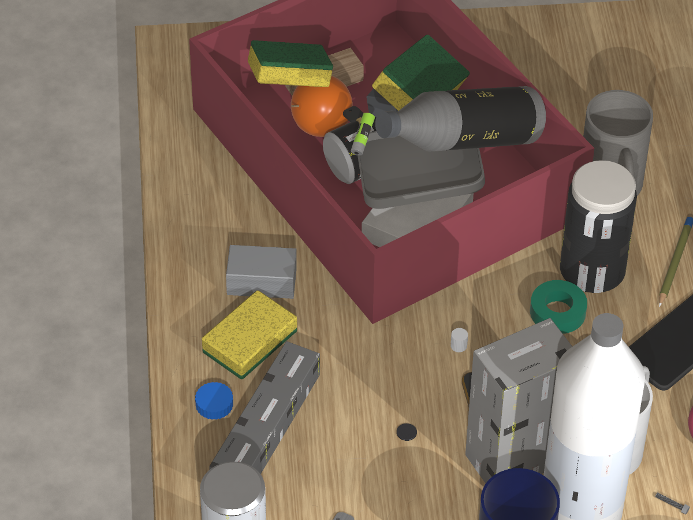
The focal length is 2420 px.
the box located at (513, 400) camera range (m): 2.47
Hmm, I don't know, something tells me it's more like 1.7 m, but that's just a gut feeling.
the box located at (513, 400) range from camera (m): 2.47
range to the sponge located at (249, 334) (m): 2.69
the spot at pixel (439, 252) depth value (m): 2.72
